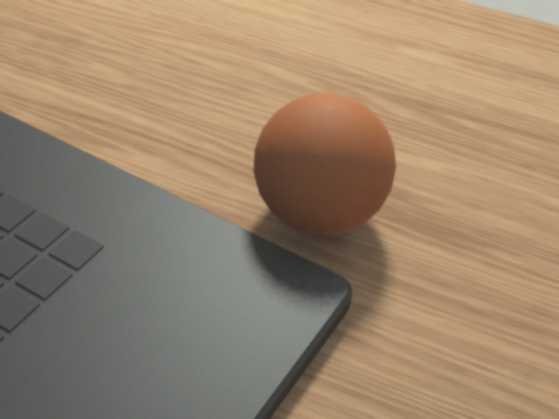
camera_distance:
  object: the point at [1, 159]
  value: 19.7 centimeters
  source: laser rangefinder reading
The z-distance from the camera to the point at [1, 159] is 19.7 centimeters.
